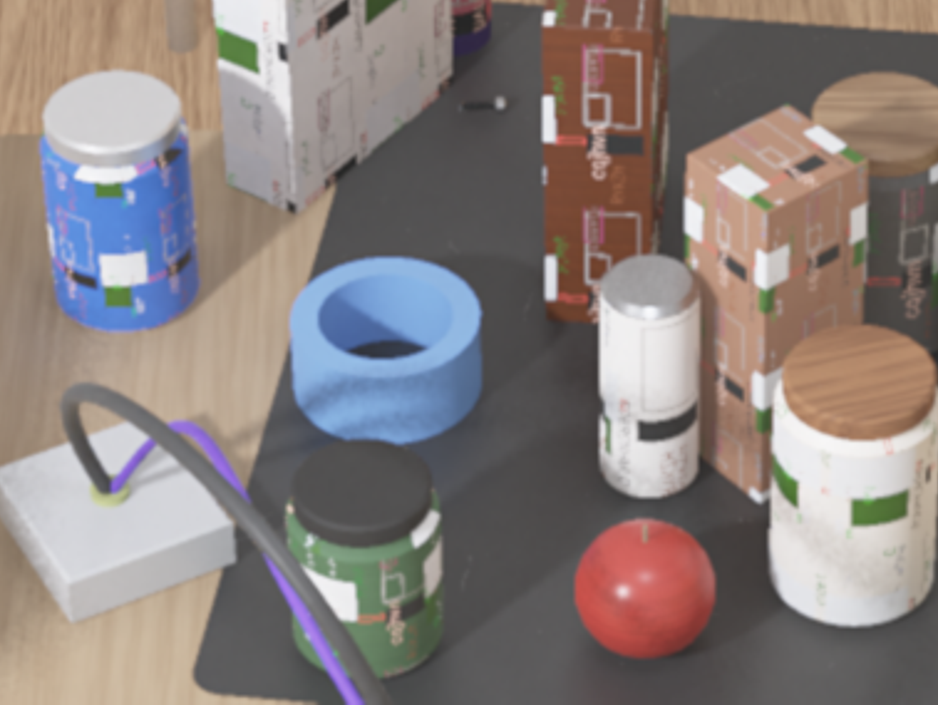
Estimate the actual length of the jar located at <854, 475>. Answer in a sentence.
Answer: The longest visible dimension of the jar located at <854, 475> is 16 centimetres.
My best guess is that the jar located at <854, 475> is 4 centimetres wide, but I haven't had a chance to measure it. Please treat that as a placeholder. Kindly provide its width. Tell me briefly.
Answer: Edge to edge, the jar located at <854, 475> spans 8 centimetres.
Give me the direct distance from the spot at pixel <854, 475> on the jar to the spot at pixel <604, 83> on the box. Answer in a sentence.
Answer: From the spot at pixel <854, 475> on the jar to the spot at pixel <604, 83> on the box it is 29 centimetres.
